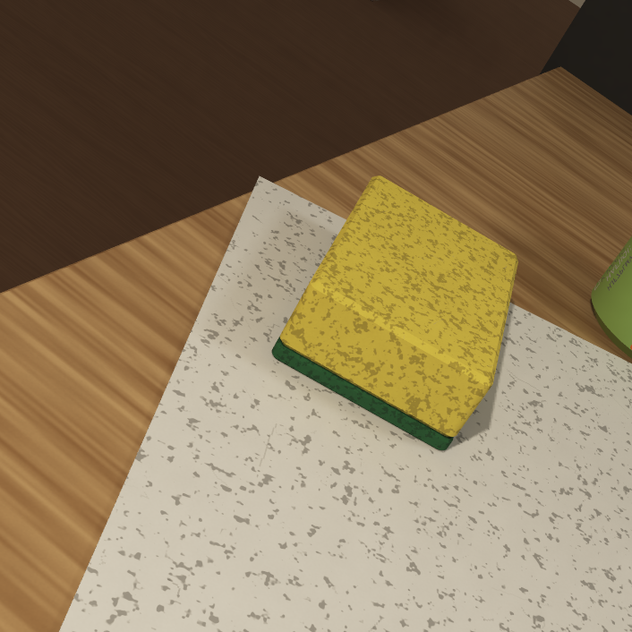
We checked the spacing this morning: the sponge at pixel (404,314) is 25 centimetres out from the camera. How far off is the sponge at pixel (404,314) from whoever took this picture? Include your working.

Distance from the camera = 25.0 cm (your figure)
Answer: 25.0 cm
